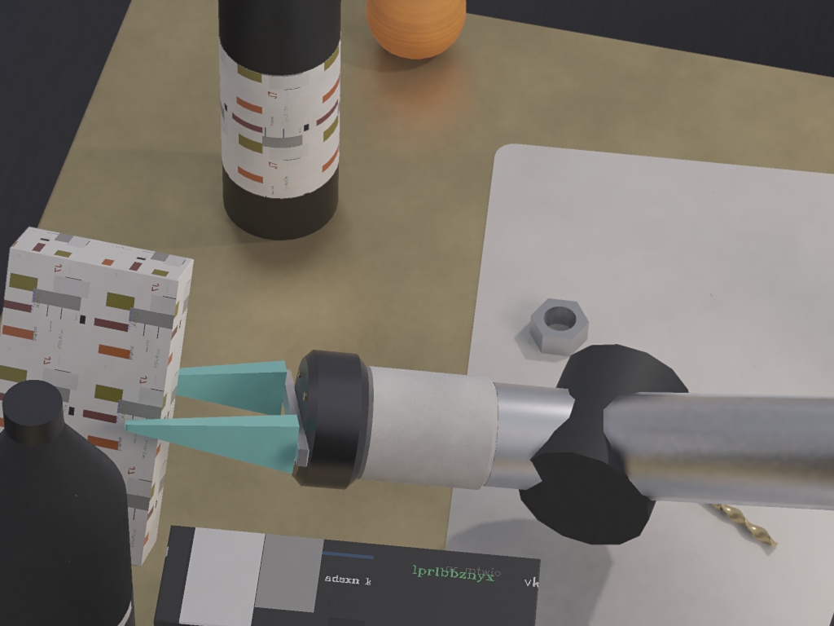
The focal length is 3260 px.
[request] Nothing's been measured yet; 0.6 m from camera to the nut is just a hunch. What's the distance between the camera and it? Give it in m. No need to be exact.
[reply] 2.1 m
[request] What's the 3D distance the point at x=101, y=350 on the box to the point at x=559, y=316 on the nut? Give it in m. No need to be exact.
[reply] 0.4 m
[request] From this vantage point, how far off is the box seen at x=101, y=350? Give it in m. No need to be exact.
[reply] 1.8 m
